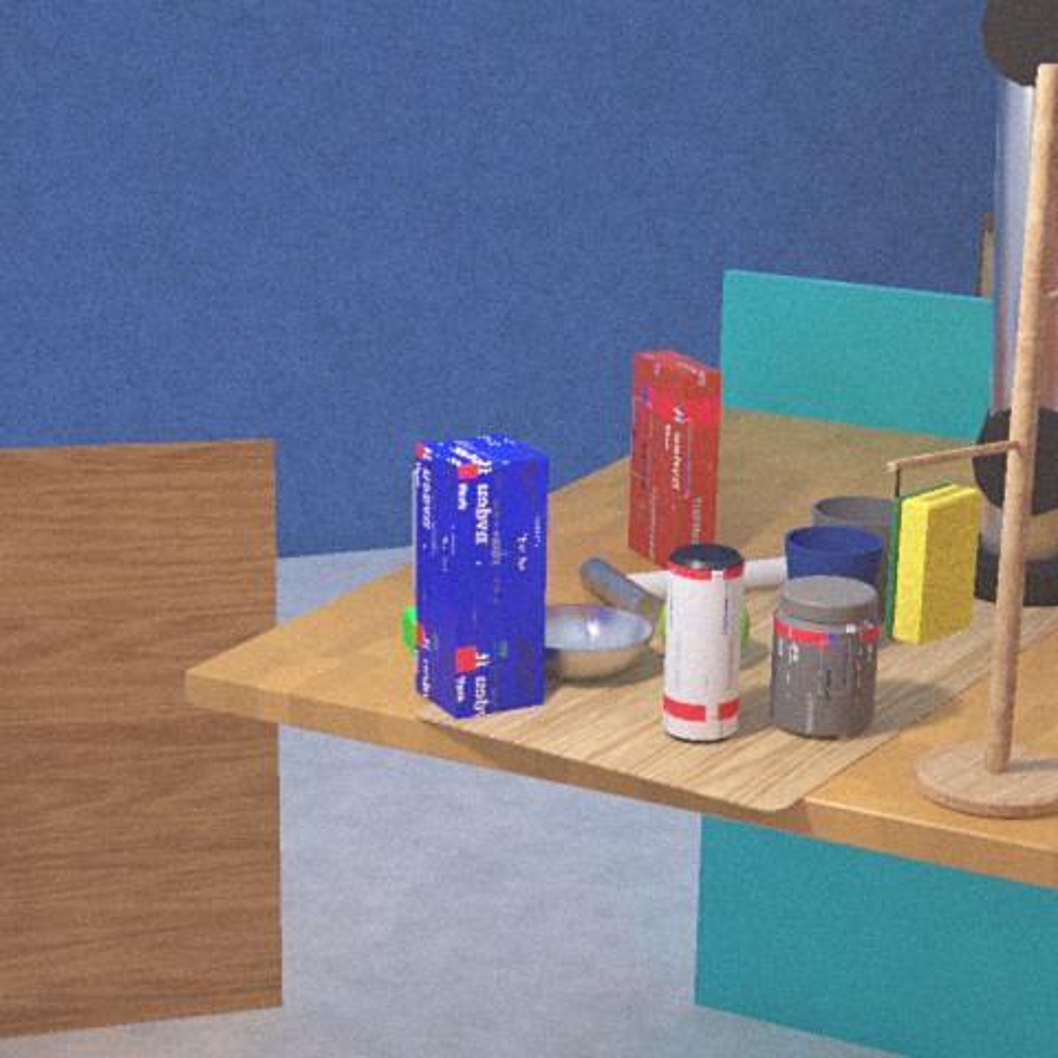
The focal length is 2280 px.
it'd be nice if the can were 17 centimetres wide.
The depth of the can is 158 centimetres.
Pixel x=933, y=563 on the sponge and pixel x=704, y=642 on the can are 25 centimetres apart.
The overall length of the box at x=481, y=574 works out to 20 centimetres.
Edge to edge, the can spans 5 centimetres.
